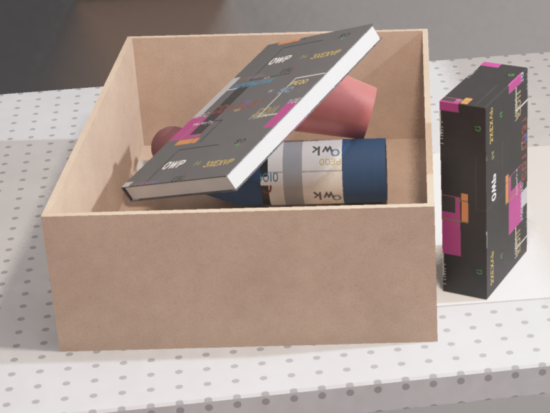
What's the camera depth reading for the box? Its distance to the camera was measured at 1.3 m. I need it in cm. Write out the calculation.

Distance from the camera ≈ 130.0 cm (as stated)
Answer: 130.0 cm
